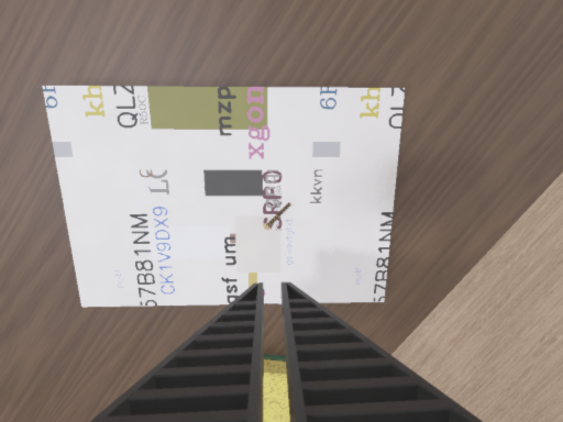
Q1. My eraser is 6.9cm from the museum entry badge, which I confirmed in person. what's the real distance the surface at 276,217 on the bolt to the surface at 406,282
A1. ~12.3cm

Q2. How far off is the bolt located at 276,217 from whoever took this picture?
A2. ~23cm

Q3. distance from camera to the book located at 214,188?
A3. ~22.7cm

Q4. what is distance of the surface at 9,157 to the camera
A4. ~23.4cm

